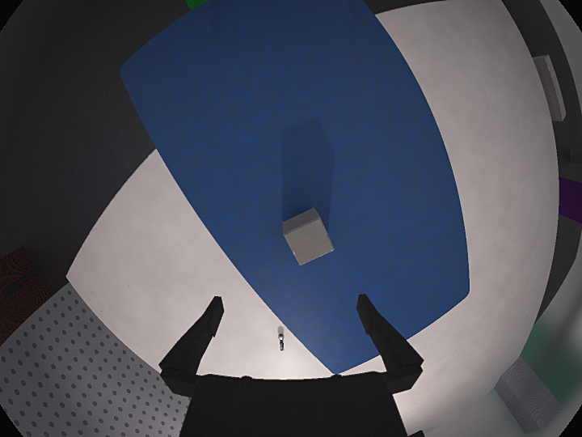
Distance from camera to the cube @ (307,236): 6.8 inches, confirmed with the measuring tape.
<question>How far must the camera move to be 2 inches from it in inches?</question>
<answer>4.8</answer>
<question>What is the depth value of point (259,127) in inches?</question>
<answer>6.9</answer>
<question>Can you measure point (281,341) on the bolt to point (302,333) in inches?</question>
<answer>1.1</answer>
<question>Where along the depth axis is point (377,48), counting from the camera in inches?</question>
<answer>6.1</answer>
